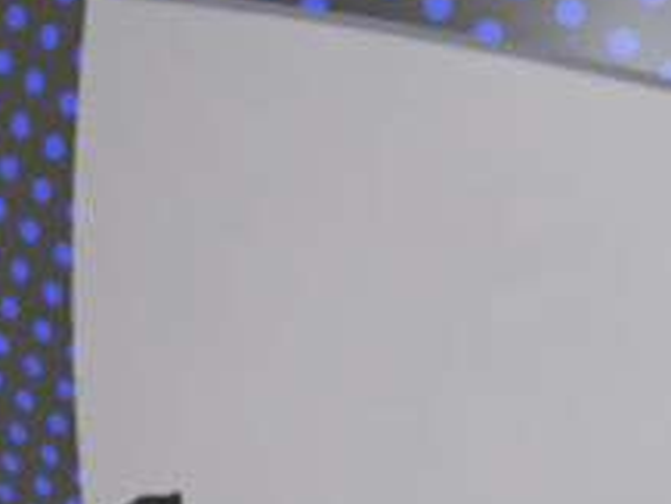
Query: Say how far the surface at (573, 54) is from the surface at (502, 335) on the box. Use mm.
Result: 57
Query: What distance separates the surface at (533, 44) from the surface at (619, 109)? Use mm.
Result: 35
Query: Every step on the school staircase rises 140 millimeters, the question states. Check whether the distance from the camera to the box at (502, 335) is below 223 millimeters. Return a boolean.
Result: True
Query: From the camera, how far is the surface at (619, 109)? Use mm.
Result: 150
